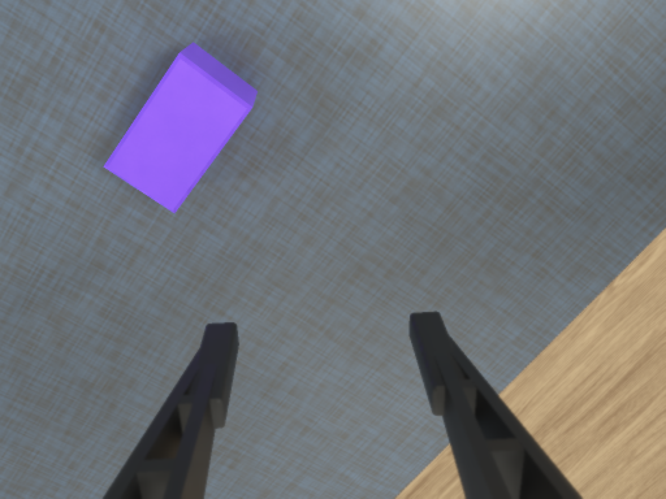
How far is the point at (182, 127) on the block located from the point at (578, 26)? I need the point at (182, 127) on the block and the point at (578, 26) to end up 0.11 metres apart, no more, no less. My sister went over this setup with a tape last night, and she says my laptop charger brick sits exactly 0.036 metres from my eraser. Approx. 0.159 metres.
